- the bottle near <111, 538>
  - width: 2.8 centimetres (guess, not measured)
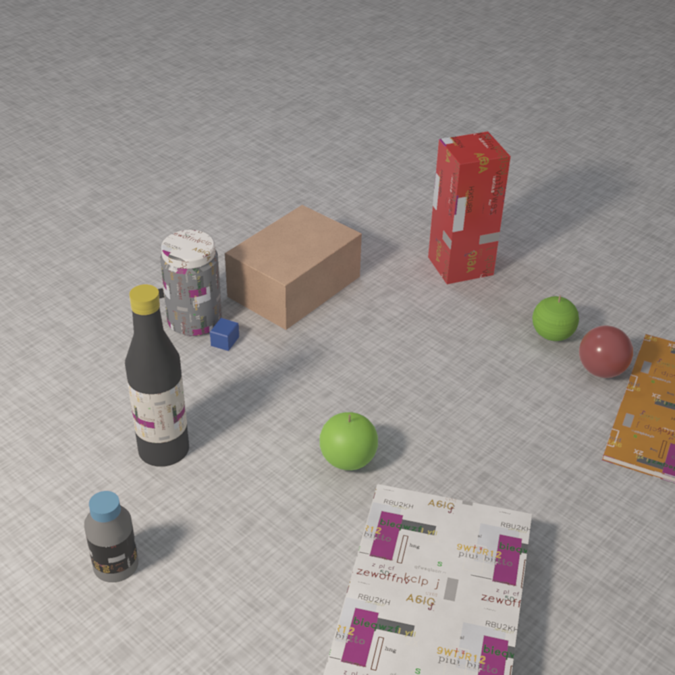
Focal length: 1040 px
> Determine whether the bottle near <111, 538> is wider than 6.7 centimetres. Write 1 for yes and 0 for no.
0
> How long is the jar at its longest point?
13.9 centimetres
